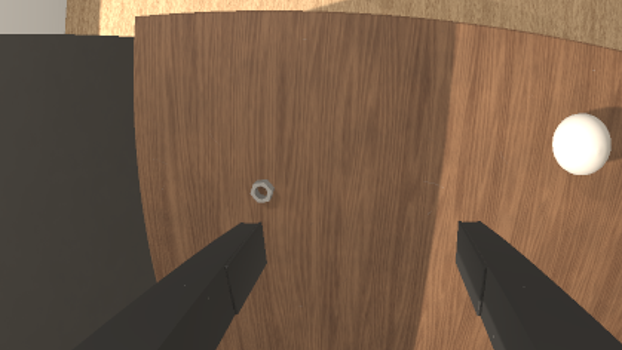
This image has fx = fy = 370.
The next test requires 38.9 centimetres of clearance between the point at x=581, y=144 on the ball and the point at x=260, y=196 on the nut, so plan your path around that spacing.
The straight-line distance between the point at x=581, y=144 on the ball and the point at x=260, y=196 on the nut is 29.4 centimetres.
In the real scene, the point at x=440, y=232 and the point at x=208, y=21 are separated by 30.1 centimetres, point to point.
